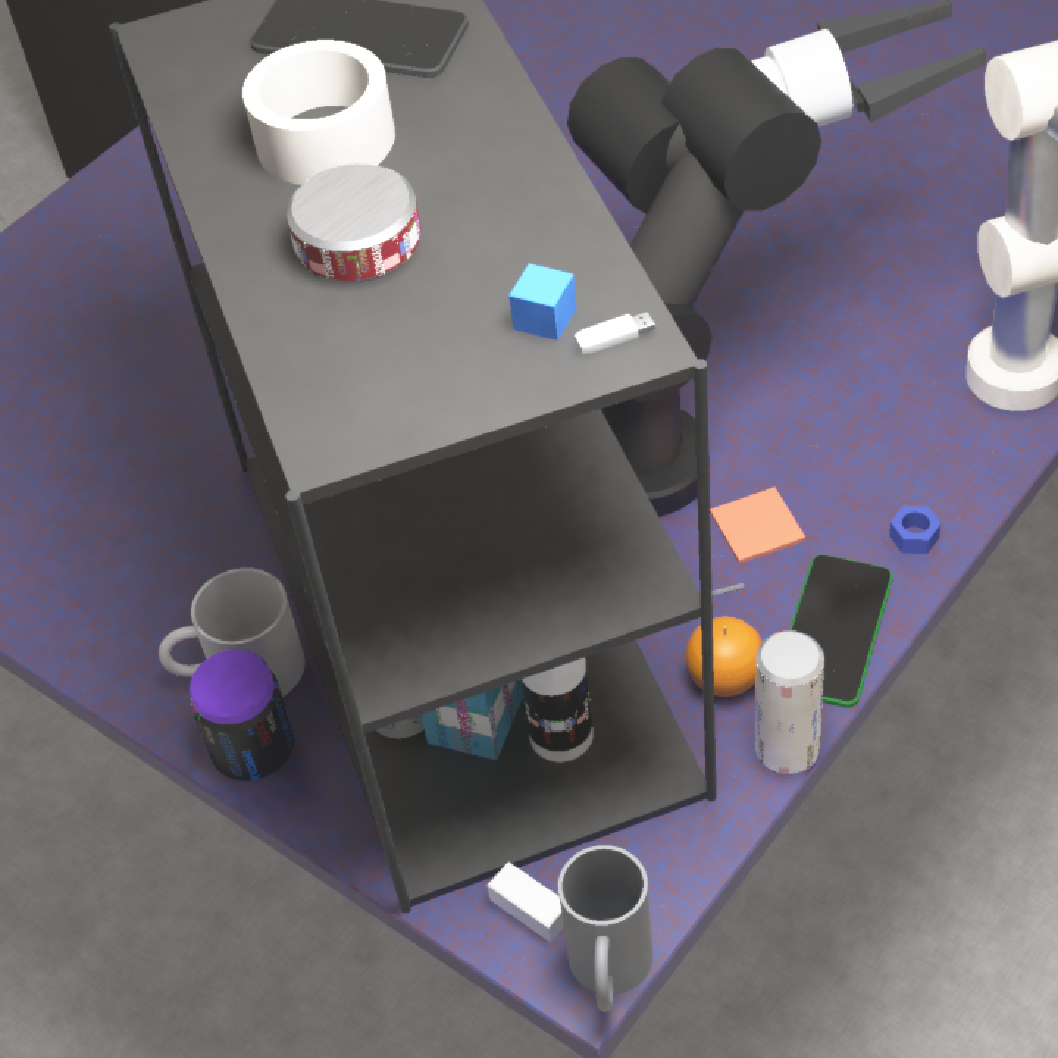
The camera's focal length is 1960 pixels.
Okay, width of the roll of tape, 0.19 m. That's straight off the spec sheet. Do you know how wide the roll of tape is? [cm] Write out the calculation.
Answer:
Physical span = 19.0 cm (given)
Answer: 19.0 cm
